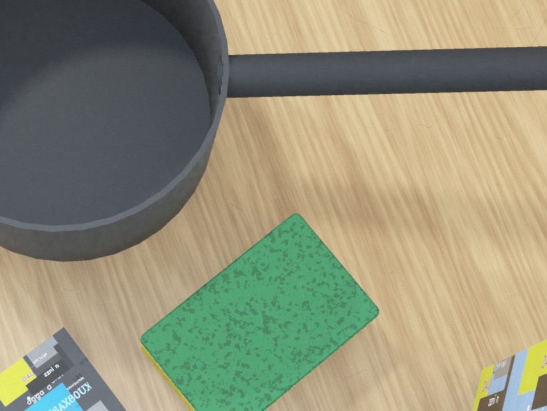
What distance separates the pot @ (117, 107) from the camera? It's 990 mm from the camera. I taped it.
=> 990 mm
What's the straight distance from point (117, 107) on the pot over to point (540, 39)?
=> 309 mm
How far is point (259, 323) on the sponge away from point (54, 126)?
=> 202 mm
